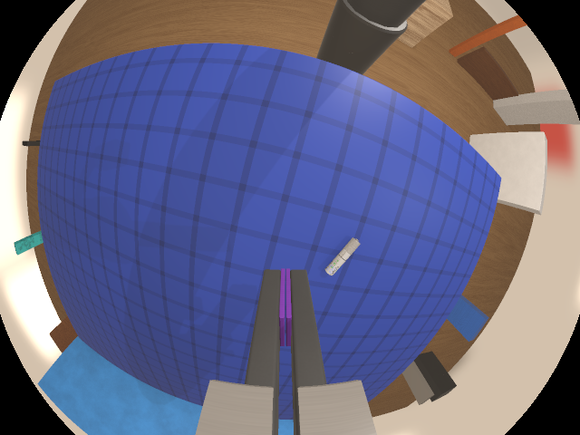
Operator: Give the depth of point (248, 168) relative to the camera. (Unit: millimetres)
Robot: 166
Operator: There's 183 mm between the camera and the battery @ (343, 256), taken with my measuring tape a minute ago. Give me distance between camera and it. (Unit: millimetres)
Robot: 183
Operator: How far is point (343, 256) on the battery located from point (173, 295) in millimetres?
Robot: 213
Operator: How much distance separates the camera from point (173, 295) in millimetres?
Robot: 199
